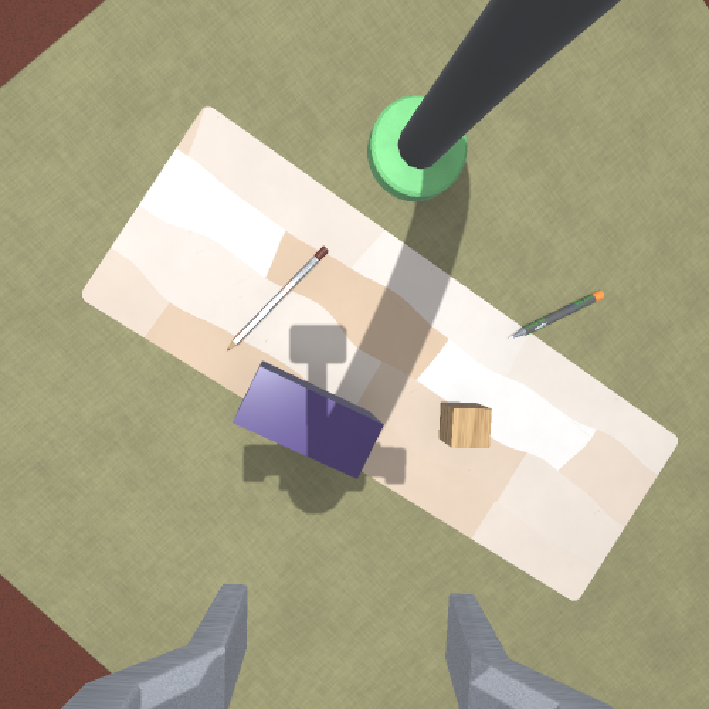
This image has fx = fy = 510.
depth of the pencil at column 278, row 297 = 46 centimetres
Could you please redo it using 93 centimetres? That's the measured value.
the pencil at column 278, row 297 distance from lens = 93 centimetres
